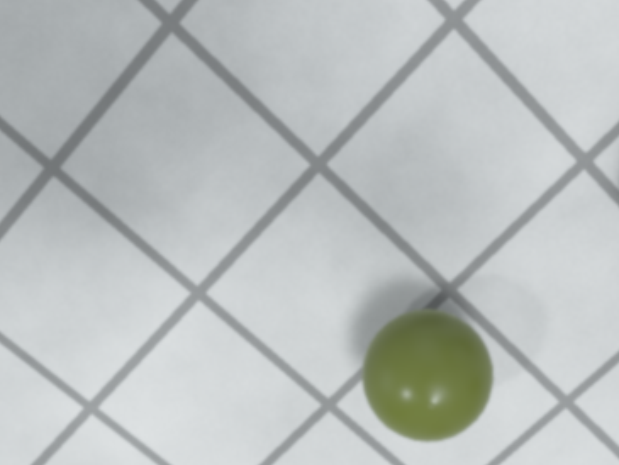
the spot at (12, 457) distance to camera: 0.209 m
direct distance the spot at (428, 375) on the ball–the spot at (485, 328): 0.037 m
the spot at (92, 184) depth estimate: 0.187 m
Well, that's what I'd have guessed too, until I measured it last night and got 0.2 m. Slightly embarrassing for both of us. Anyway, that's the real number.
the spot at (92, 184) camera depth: 0.2 m
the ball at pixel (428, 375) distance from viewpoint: 0.165 m
